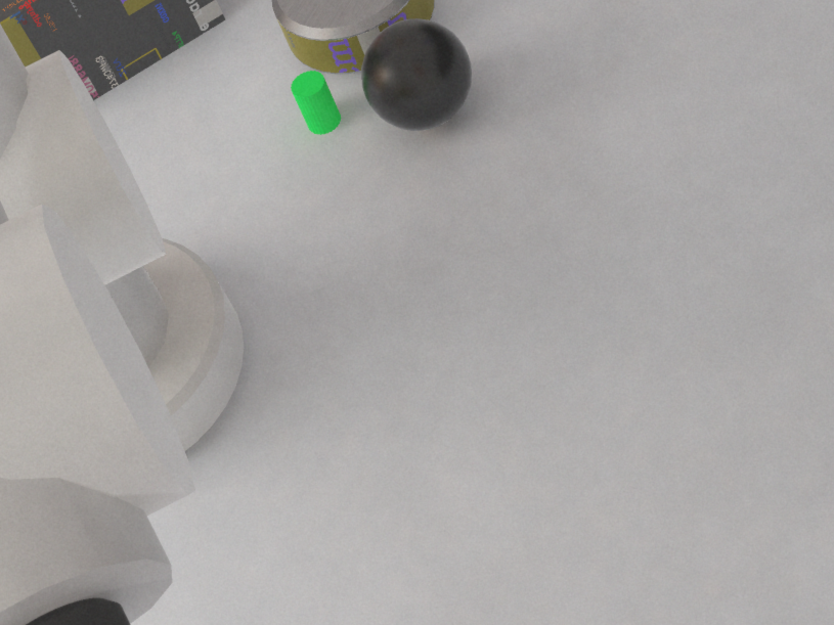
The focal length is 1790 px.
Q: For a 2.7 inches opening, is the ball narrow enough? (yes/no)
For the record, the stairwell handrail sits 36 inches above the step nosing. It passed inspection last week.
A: yes
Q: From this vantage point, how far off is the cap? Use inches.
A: ~36.6 inches
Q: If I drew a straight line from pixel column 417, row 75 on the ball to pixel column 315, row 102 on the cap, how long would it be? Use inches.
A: ~2.7 inches
